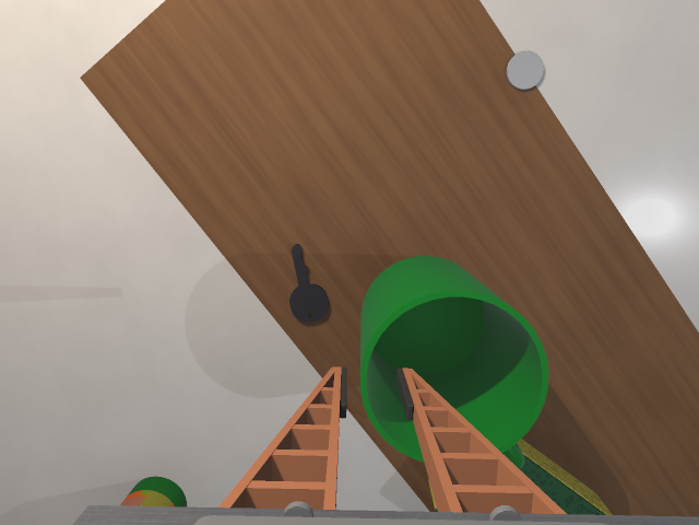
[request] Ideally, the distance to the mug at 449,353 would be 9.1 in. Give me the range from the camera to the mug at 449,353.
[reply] approx. 11.7 in
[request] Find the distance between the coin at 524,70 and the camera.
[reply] approx. 10.5 in
